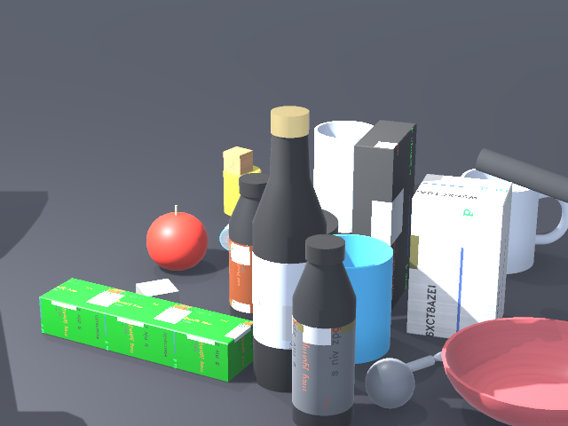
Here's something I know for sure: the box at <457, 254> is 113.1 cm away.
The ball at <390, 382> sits 101.9 cm from the camera.
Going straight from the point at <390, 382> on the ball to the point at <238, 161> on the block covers 47.6 cm.
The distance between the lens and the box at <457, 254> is 113.1 cm.
